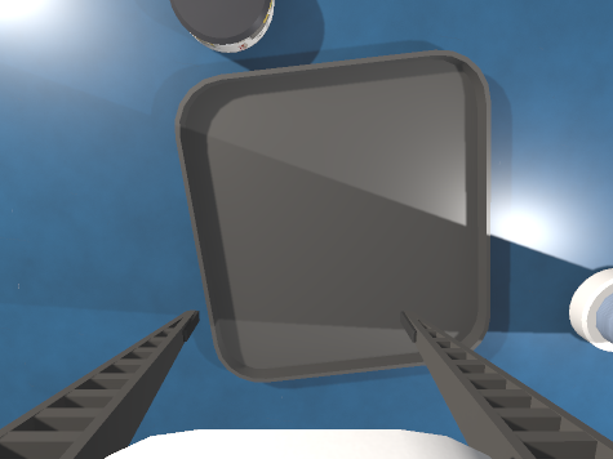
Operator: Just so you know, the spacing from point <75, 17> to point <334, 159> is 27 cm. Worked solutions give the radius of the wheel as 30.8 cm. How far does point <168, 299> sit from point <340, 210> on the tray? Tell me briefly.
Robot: Going straight from point <340, 210> on the tray to point <168, 299> covers 20.8 cm.
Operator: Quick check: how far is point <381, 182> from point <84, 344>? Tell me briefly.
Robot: From point <381, 182> to point <84, 344> it is 36.8 cm.
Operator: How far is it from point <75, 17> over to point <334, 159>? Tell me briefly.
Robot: A string stretched from point <75, 17> to point <334, 159> would measure 27 cm.
